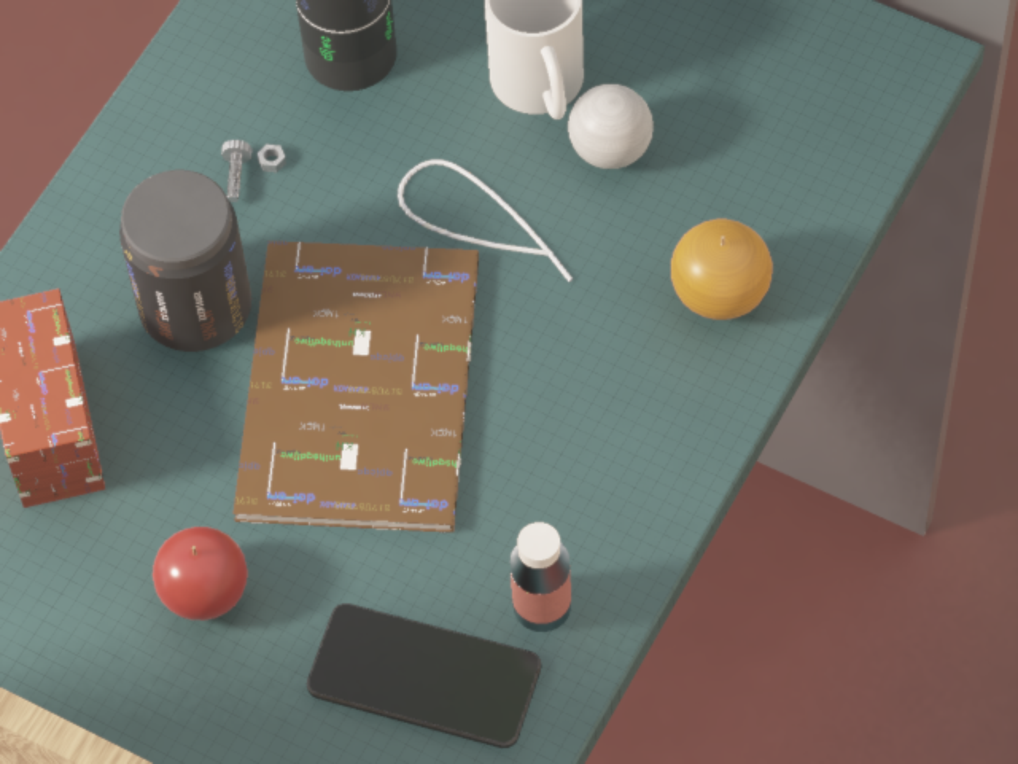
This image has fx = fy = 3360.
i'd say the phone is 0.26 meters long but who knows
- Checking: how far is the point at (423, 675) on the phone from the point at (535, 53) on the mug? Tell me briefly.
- My estimate is 0.51 meters.
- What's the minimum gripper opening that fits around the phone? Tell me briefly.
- About 0.08 meters.
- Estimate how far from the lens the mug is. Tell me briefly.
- The mug sits about 2.63 meters away.
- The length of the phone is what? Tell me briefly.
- Probably 0.16 meters.
